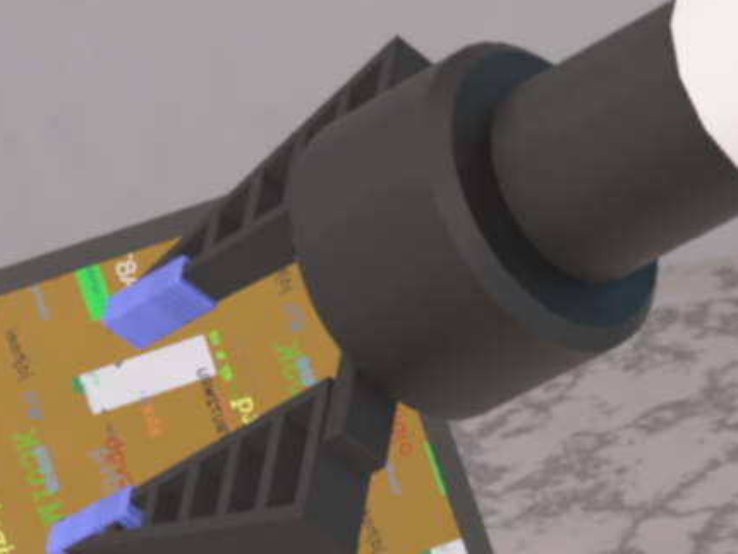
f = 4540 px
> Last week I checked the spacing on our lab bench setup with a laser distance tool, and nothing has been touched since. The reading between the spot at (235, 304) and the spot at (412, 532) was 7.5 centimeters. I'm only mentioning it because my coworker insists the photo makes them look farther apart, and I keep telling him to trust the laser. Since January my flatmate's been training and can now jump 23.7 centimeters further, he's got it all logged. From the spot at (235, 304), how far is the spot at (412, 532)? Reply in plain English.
According to the information above, 7.5 centimeters.
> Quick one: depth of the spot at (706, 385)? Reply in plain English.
That's 304.3 centimeters.
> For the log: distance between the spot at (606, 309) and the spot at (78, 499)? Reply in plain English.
I get 47.6 centimeters.
